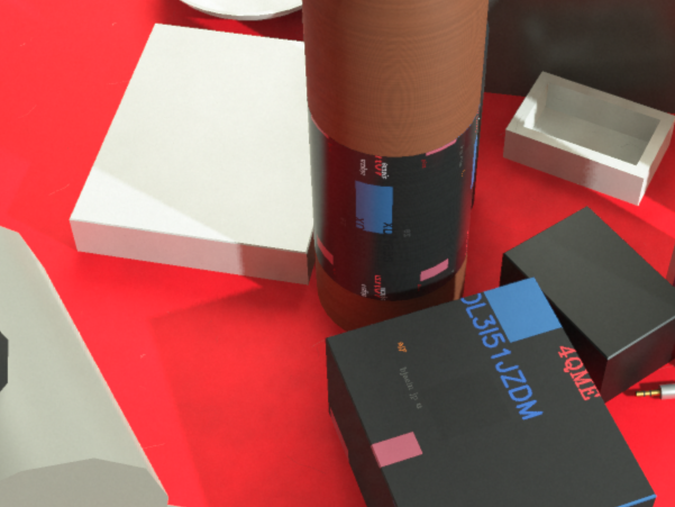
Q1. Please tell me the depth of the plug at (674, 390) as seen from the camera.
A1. It's roughly 735 mm from the lens.

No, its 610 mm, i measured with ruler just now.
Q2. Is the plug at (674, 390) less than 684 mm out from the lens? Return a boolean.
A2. true

